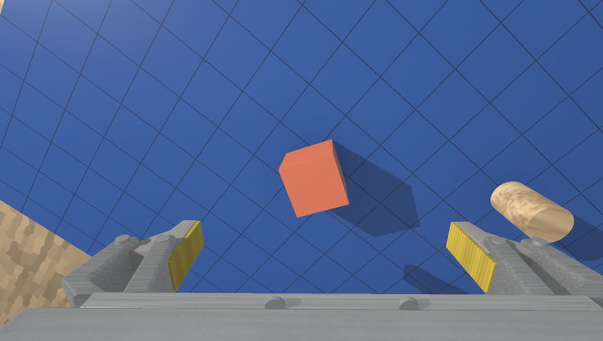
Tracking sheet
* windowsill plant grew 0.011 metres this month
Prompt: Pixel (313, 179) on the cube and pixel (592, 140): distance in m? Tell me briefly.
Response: A straight line from pixel (313, 179) on the cube to pixel (592, 140) would be 0.169 metres long.

